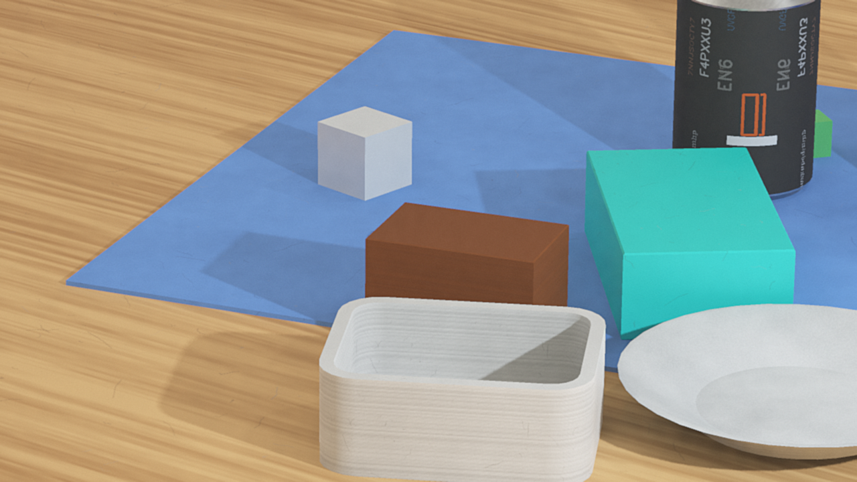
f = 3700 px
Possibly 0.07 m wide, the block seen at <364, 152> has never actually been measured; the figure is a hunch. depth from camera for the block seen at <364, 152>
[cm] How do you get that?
Actual size ≈ 4.9 cm
Opposite edges: (318, 153), (411, 153)
Size in pixels = 411 - 318 = 93 px
Depth = focal length × actual size / size in pixels = 3700 × 4.9 / 93 = 194.9 cm
